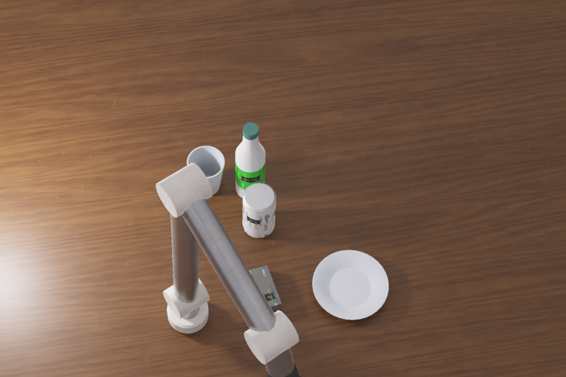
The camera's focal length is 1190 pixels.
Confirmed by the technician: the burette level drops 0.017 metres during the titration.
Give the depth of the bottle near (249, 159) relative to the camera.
2.34 metres
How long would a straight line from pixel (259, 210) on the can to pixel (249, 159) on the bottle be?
0.1 metres
